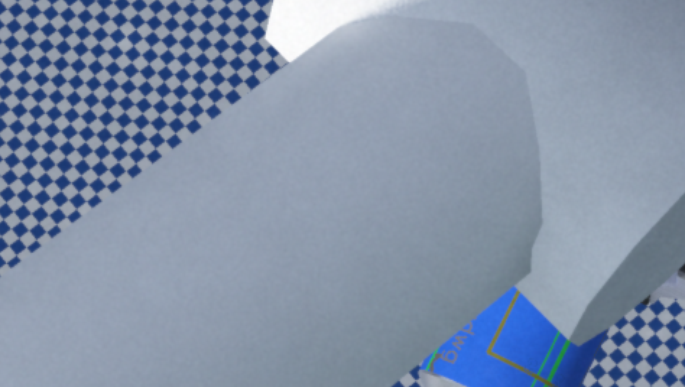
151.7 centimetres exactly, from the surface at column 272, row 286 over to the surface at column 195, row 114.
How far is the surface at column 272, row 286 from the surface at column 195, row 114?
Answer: 151.7 centimetres
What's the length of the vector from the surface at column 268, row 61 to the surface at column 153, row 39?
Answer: 8.9 centimetres
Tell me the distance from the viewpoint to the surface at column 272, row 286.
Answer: 61.8 centimetres
